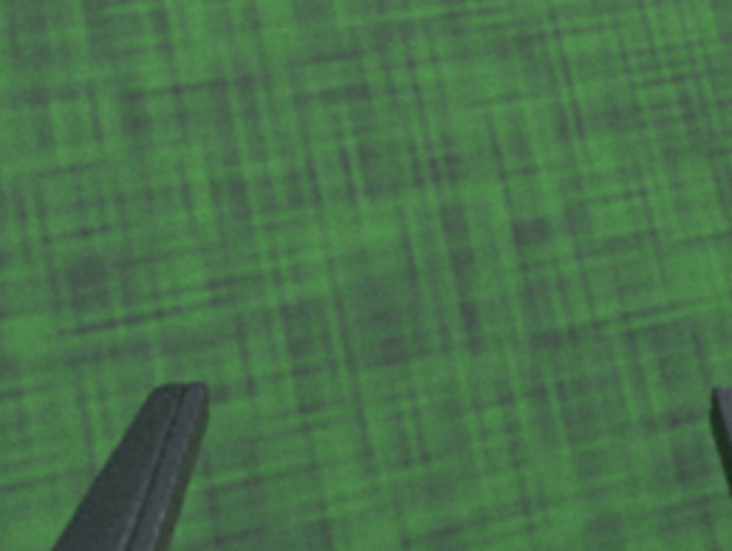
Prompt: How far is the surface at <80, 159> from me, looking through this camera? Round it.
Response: 37cm.

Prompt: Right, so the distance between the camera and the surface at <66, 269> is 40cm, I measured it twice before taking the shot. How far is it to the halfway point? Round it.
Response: 20cm.

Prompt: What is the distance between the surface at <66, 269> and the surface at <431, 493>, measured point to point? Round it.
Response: 14cm.

